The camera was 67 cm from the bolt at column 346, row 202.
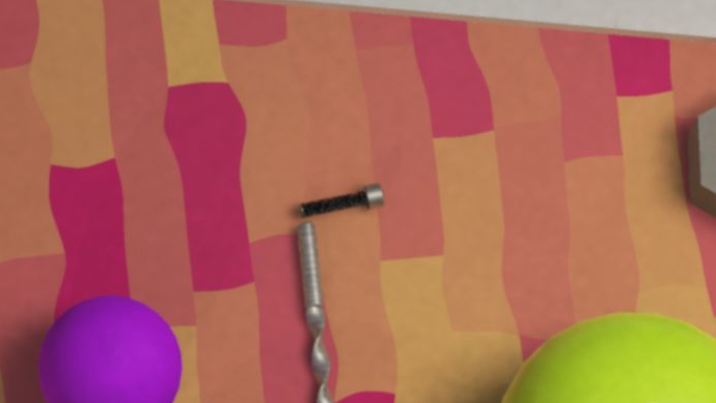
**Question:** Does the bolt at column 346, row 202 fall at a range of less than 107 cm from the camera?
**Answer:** Yes

